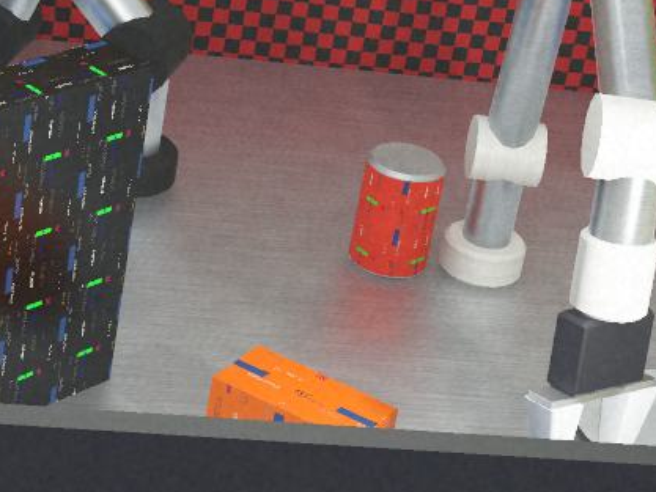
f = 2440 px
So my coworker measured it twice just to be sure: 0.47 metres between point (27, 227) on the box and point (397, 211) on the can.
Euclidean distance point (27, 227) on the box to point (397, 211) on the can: 0.47 metres
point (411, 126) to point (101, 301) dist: 0.68 metres
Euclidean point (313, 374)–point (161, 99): 0.46 metres
